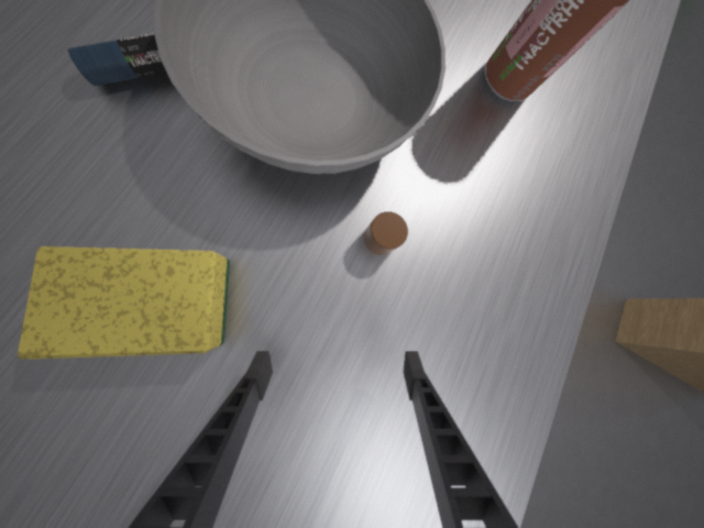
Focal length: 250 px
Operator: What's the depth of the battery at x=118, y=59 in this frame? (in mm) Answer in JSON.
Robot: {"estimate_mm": 170}
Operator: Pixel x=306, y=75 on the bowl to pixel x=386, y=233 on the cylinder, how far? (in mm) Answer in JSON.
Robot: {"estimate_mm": 151}
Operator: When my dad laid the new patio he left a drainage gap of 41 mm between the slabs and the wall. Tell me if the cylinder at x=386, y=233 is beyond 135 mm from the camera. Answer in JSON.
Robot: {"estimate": true}
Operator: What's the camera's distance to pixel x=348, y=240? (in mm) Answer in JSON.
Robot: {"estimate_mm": 195}
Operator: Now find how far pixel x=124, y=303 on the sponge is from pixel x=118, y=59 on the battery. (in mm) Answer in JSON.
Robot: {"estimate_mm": 166}
